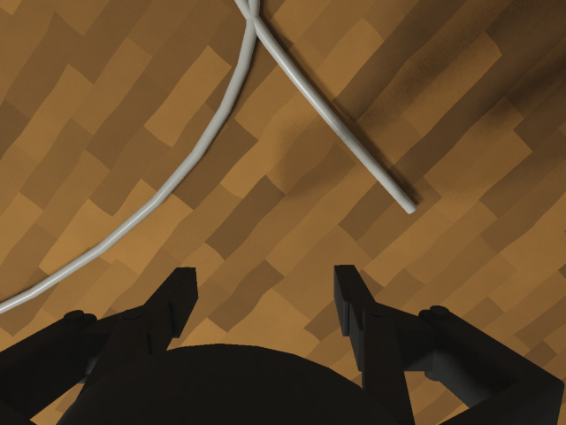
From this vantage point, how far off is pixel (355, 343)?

Roughly 3.9 inches.

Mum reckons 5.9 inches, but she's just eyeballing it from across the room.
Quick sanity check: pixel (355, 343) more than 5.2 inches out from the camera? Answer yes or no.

No.

